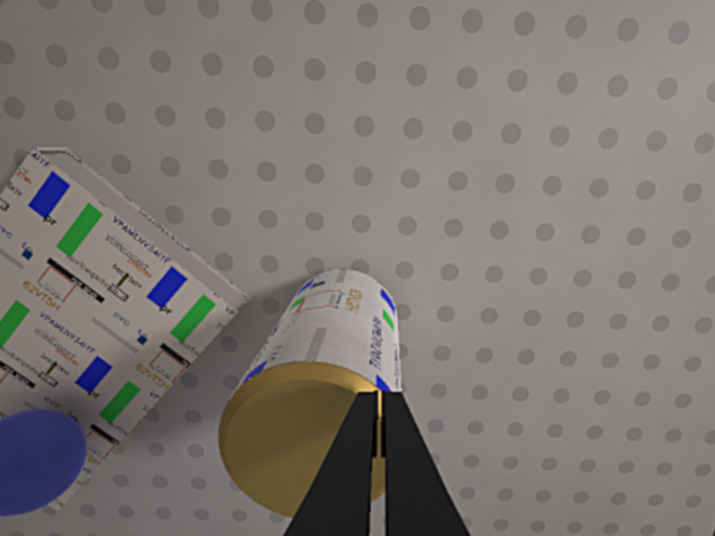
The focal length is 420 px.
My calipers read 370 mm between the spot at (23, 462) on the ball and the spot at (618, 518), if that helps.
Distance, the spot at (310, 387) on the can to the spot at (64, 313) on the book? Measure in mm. 183 mm
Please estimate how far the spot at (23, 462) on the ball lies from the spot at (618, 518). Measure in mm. 370 mm
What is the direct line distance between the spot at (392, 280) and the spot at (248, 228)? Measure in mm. 90 mm
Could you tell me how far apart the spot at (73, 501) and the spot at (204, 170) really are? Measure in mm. 258 mm
